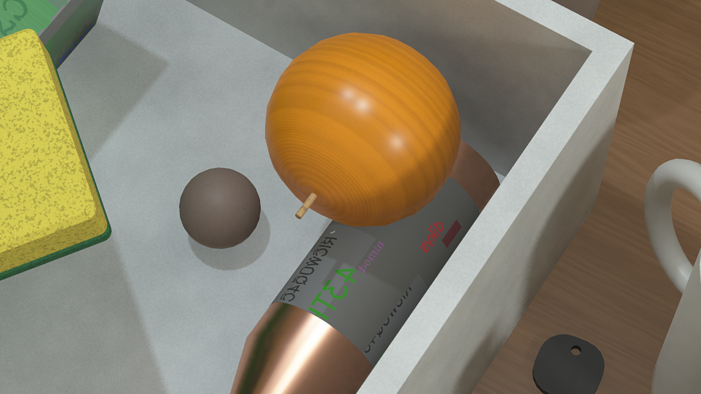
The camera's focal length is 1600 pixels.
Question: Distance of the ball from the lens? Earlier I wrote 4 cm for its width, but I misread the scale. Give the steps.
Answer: Real size: about 3.1 cm
Edge pixels: (179, 208), (260, 208)
Size in the image = 260 - 179 = 81 px
Depth = focal length * real size / size in the image = 1600 * 3.1 / 81 = 61.2 cm
